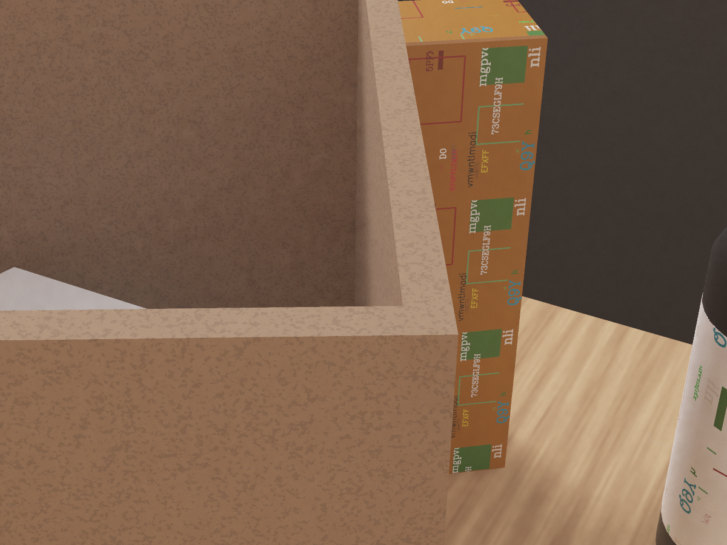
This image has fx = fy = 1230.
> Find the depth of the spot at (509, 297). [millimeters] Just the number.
445
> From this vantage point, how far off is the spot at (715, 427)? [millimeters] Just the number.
401
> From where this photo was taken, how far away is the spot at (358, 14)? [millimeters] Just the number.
357
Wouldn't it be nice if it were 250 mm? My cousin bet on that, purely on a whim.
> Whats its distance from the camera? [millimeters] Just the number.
357
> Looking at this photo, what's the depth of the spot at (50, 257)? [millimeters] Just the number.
404
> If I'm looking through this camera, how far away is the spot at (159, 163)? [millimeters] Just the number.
387
